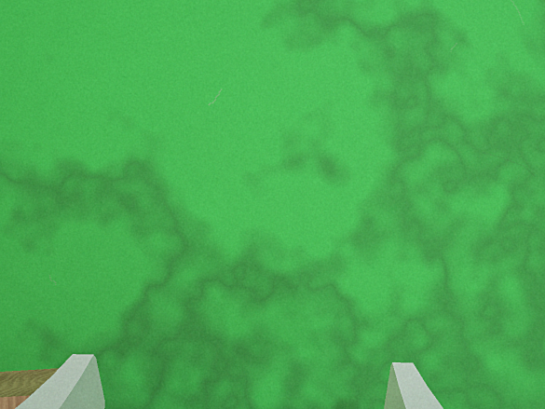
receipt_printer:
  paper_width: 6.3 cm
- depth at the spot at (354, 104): 14.4 cm
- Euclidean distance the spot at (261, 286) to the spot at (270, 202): 2.5 cm
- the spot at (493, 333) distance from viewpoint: 14 cm
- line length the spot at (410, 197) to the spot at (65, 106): 10.5 cm
